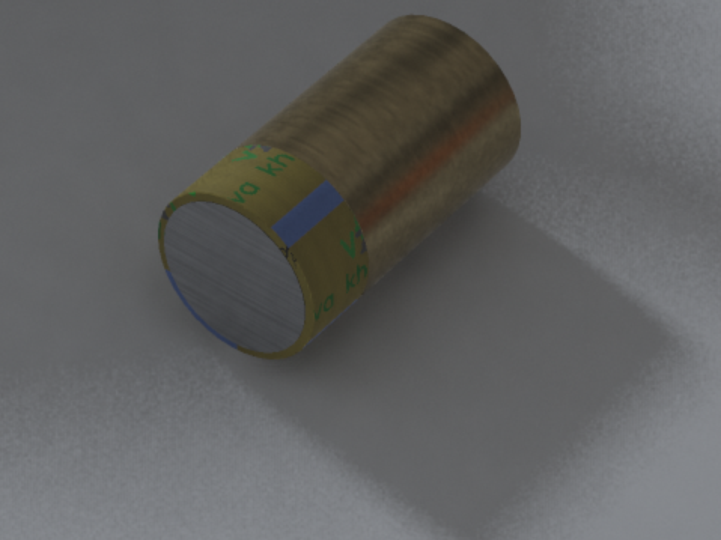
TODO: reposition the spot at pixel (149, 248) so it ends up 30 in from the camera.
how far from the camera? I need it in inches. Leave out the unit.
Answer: 25
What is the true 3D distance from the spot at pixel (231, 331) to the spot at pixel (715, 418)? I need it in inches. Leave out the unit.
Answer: 3
